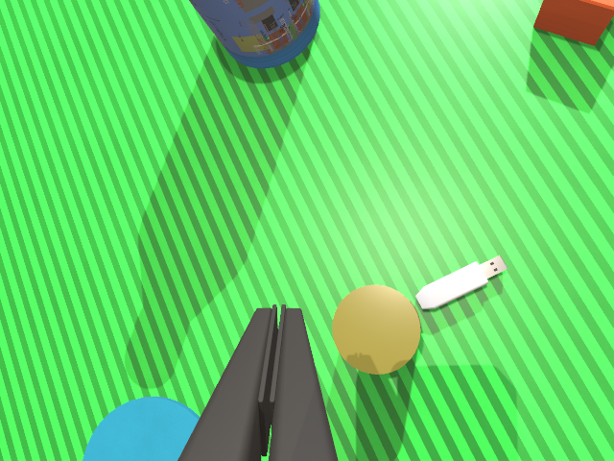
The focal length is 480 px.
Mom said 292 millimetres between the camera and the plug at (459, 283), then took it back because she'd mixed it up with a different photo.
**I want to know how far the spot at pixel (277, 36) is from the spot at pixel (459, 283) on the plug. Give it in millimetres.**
About 173 millimetres.

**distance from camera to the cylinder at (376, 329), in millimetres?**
About 227 millimetres.

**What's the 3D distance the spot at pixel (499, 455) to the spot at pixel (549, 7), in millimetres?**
About 234 millimetres.

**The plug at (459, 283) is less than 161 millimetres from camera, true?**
No.

